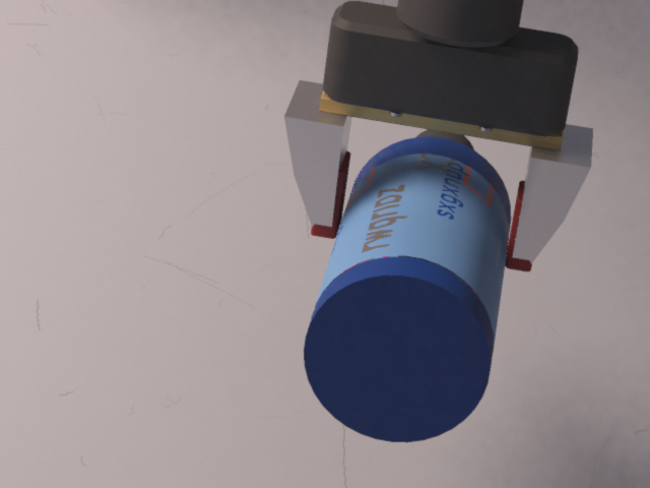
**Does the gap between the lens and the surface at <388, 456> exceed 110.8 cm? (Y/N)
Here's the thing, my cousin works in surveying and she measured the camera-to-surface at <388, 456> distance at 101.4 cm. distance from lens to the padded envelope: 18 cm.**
N.

